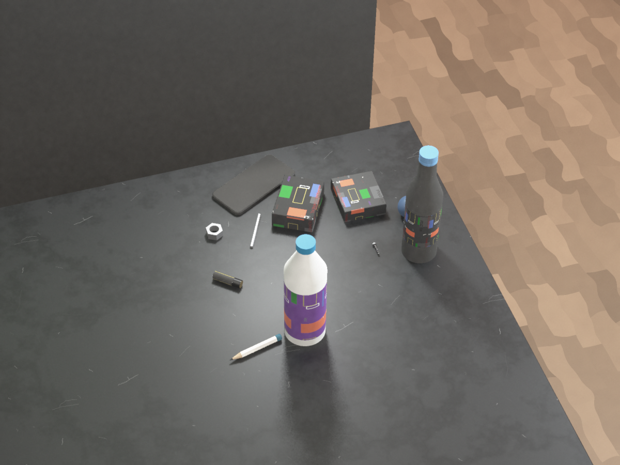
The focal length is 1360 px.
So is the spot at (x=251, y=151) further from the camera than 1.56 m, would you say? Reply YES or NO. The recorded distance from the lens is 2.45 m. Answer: YES
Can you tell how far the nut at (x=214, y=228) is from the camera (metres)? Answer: around 2.05 m
